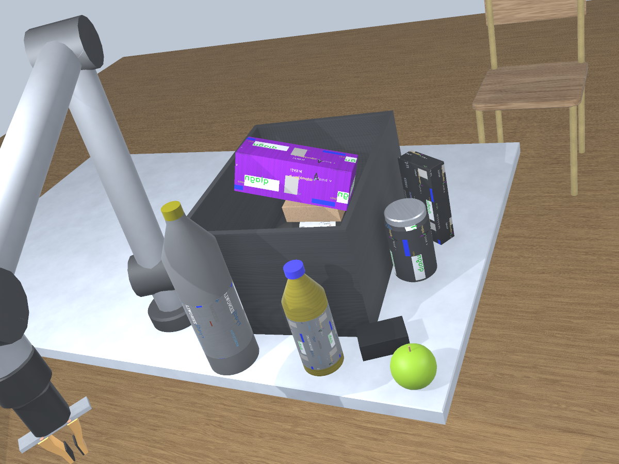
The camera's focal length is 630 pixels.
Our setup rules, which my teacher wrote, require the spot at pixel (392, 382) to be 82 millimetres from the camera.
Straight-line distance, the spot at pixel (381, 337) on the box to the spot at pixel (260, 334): 238 millimetres.
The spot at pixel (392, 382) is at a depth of 952 millimetres.
